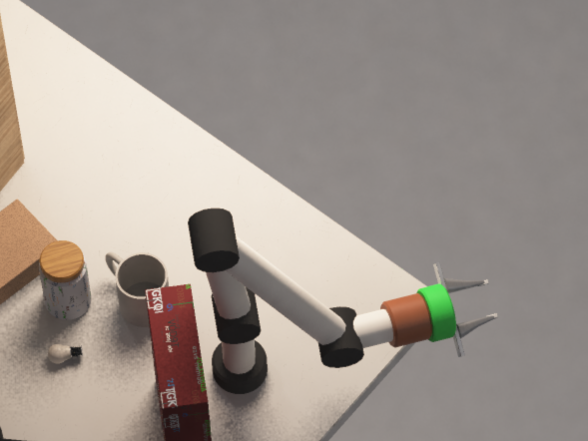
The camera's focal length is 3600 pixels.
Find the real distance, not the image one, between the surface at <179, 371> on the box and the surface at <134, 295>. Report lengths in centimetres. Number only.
38
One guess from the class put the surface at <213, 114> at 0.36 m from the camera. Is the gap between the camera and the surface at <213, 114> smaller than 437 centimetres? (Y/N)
N
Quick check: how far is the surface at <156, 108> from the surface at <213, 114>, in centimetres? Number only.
107
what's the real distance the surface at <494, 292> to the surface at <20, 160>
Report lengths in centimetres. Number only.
121
